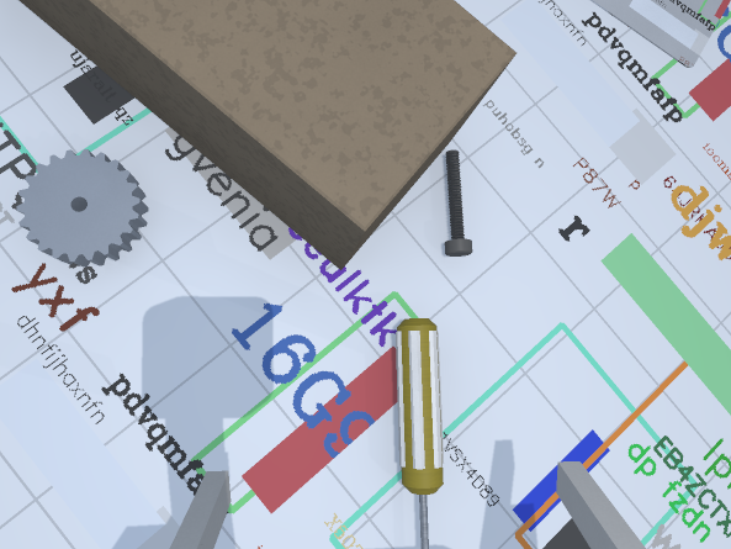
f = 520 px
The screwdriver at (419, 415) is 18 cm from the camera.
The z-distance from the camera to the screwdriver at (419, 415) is 18 cm.
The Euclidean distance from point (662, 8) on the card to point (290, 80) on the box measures 19.6 cm.
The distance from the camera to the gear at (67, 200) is 17.8 cm.
